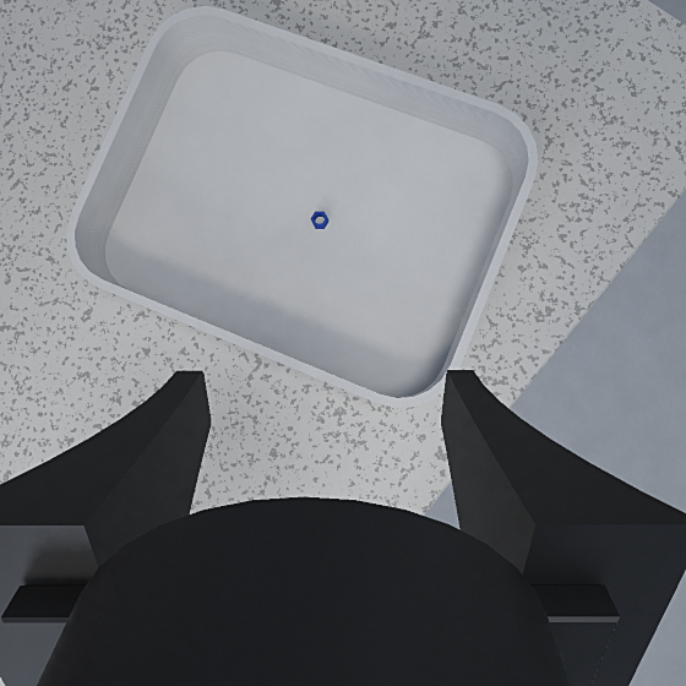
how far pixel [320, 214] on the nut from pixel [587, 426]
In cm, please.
102.8 centimeters.

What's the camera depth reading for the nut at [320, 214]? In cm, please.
43 centimeters.

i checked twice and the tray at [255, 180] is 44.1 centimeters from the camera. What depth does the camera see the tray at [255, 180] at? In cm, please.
44.1 centimeters.

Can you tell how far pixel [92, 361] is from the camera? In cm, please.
43.9 centimeters.

